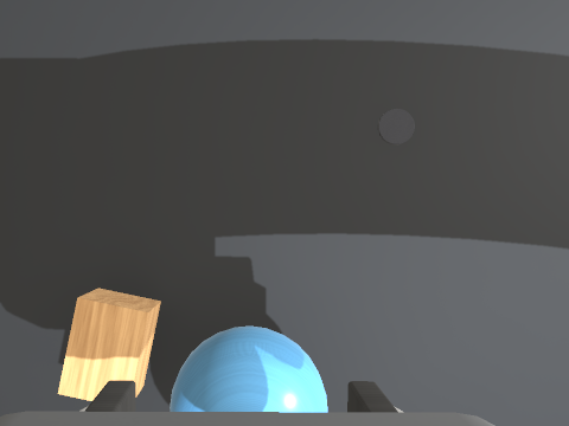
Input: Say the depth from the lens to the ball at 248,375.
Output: about 6.1 in
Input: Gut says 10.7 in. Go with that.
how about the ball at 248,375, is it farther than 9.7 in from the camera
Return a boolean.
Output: false
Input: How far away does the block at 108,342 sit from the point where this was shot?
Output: about 7.2 in
